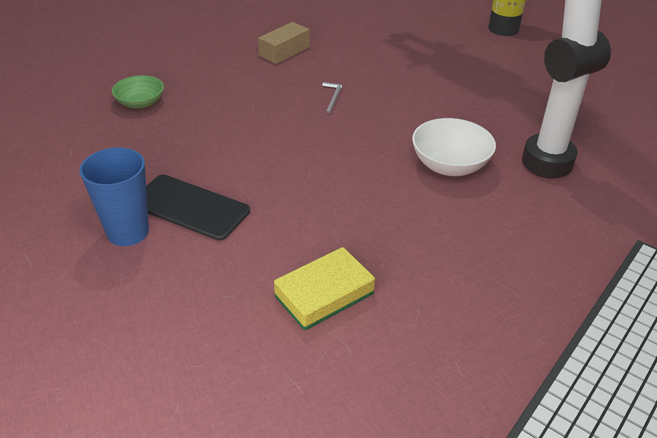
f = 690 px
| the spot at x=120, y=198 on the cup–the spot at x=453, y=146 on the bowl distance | 50.1 centimeters |
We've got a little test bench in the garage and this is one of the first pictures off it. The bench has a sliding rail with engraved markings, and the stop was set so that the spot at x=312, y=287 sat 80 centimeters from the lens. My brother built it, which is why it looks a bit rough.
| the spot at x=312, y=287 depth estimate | 80 centimeters |
